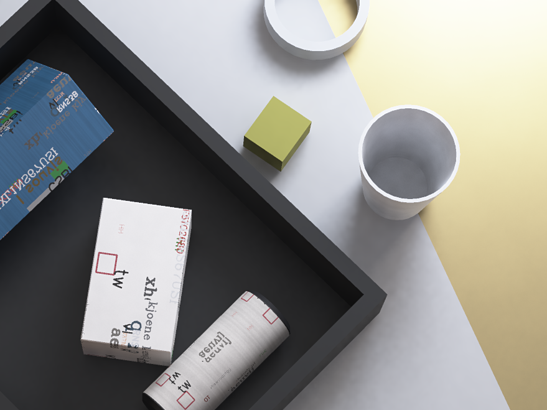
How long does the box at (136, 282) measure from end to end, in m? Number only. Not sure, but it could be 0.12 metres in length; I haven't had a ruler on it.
0.14

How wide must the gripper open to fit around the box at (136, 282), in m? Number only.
0.08

